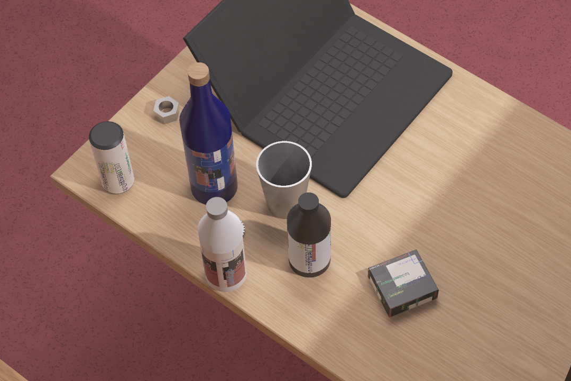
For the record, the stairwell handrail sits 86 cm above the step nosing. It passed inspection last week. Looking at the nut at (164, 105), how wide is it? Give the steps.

Distance from the camera: about 203.0 cm
Opposite edges: (154, 113), (179, 106)
Size in pixels = sqrt((179 - 154)^2 + (113 - 106)^2) = 26 px
Focal length: about 1220 px
Physical size = distance from the camera * size in pixels / focal length = 203.0 * 26 / 1220 = 4.3 cm
